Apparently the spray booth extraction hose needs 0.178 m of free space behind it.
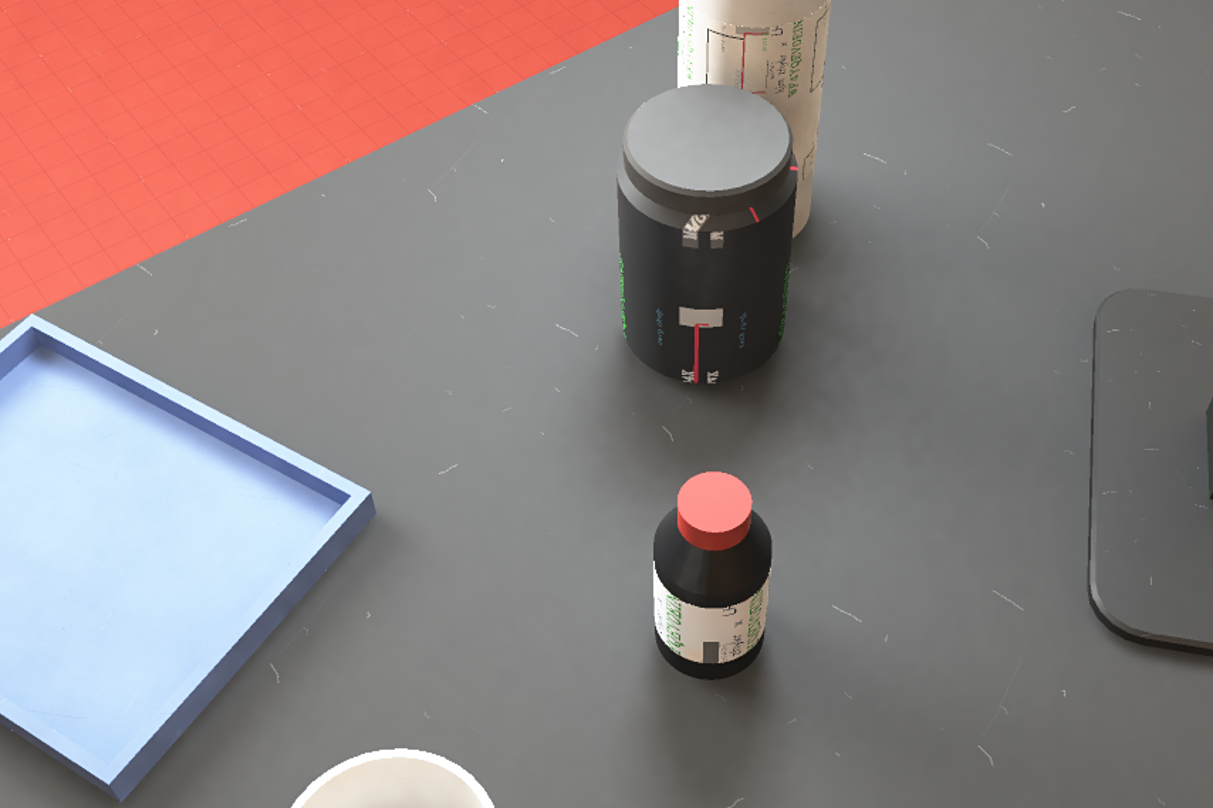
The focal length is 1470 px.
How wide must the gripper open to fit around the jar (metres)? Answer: 0.082 m.
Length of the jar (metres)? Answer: 0.149 m.
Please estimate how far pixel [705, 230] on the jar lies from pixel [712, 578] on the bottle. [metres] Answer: 0.169 m.
